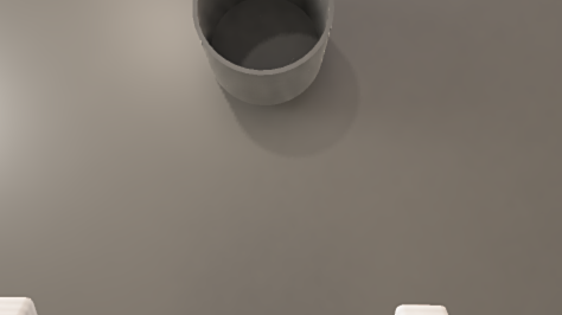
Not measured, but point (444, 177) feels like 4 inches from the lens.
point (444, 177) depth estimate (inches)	15
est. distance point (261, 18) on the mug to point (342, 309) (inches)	9
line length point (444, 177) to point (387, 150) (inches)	2
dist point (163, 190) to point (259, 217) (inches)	3
